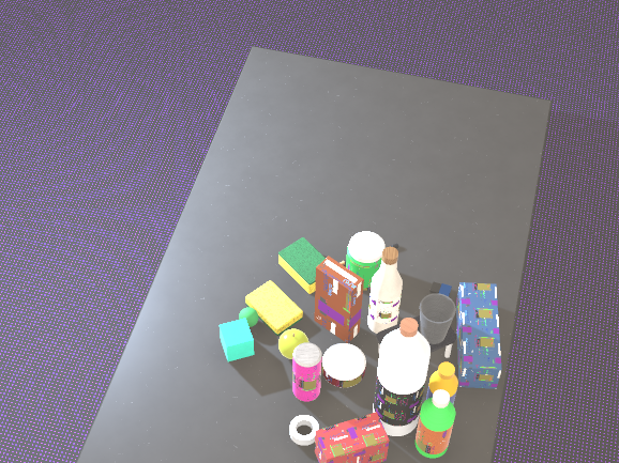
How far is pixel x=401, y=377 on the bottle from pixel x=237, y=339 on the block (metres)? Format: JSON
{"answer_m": 0.38}
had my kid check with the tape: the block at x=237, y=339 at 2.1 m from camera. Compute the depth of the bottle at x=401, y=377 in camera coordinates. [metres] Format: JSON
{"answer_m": 1.87}
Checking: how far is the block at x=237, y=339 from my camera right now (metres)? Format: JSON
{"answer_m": 2.1}
